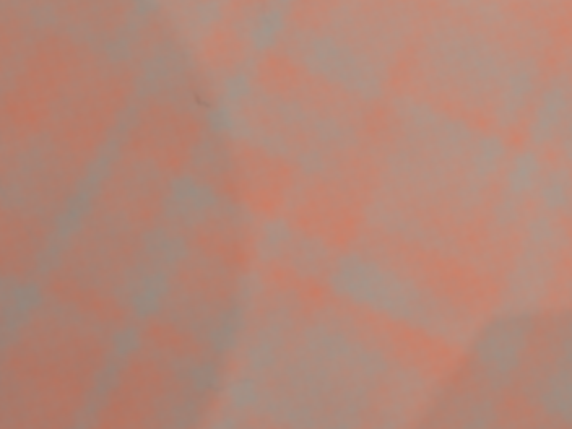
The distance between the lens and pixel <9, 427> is 0.164 m.
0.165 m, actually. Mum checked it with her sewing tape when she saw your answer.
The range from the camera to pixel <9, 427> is 0.165 m.
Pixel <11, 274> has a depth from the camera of 0.171 m.
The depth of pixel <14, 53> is 0.181 m.
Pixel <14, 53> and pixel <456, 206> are 0.069 m apart.
